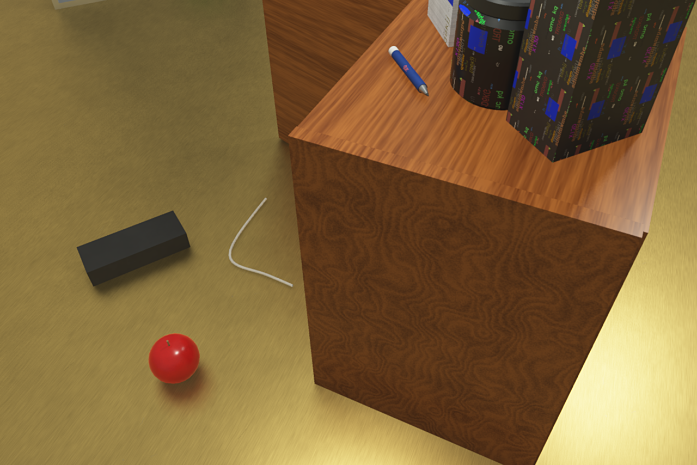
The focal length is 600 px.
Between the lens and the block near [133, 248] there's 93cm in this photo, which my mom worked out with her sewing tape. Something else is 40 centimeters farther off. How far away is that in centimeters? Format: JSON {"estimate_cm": 133}
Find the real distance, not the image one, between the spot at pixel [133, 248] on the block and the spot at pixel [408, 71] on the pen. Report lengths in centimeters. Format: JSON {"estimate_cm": 56.2}
